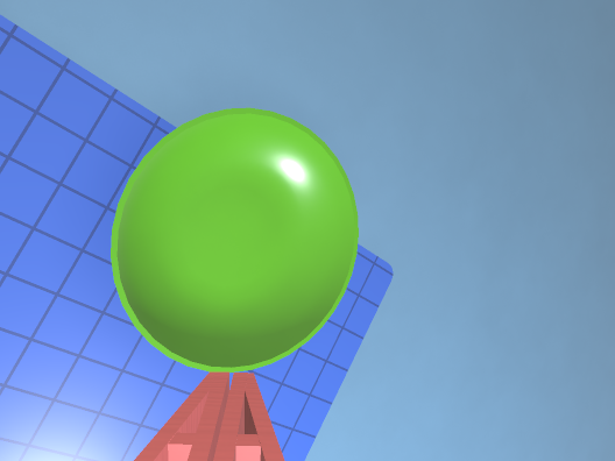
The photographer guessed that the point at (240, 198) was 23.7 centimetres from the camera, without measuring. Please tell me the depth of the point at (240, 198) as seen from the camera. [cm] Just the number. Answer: 28
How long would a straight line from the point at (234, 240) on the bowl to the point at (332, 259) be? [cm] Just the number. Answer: 6.3
